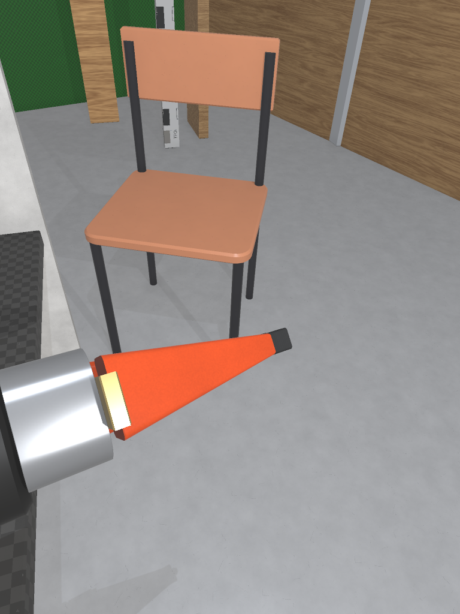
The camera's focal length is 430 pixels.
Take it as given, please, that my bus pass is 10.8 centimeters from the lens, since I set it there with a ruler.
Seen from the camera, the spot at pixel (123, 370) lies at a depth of 15.9 centimeters.
